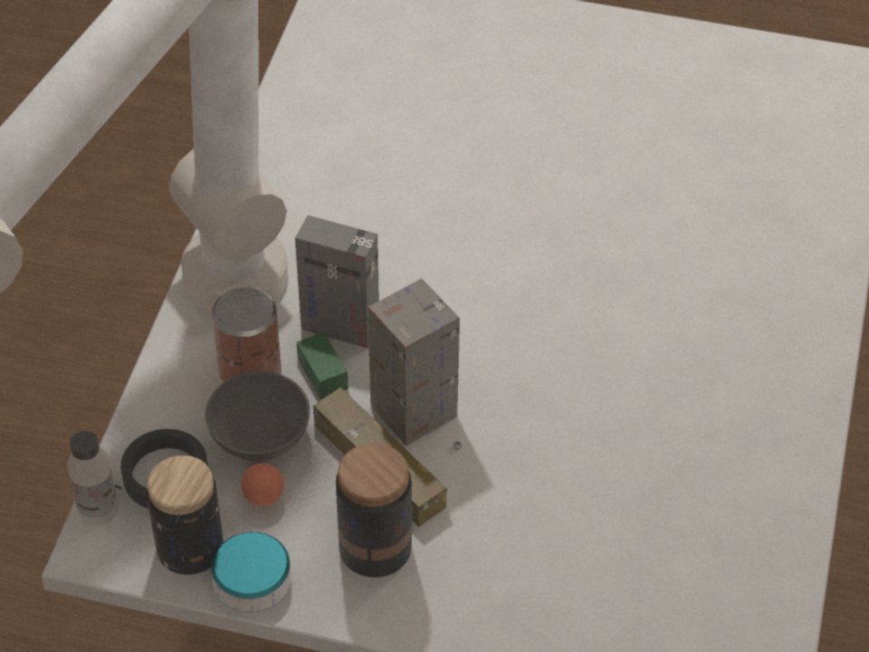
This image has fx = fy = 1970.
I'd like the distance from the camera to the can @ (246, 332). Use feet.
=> 7.3
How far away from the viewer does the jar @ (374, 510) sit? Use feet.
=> 6.7
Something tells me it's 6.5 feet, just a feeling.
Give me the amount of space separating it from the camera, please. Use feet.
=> 6.7
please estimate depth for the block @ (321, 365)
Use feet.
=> 7.5
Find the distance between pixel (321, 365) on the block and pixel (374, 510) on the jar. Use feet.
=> 1
